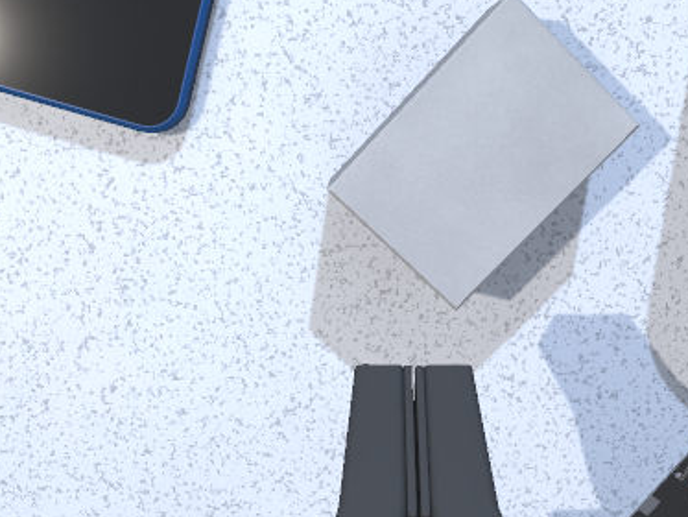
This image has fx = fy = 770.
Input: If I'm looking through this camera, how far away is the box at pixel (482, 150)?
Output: 7.5 inches
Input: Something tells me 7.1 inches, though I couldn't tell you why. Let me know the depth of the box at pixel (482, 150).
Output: 7.5 inches
